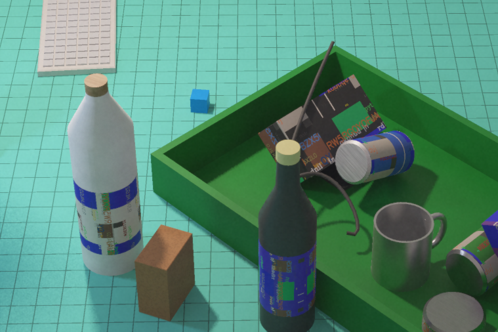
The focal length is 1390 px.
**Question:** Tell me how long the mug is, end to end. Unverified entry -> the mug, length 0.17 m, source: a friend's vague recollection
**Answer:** 0.12 m.

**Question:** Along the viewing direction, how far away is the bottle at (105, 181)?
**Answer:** 1.86 m.

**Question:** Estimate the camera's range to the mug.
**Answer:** 1.9 m.

